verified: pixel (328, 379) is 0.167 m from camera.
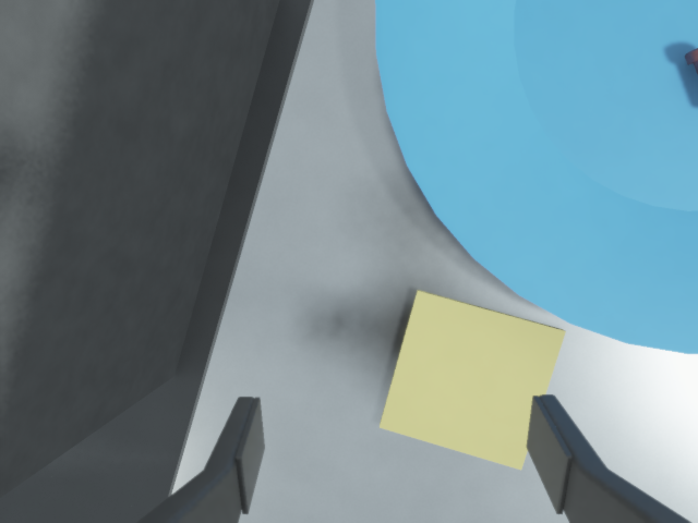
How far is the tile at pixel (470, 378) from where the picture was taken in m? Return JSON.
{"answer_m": 0.159}

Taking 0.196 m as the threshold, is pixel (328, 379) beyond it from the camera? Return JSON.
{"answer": false}

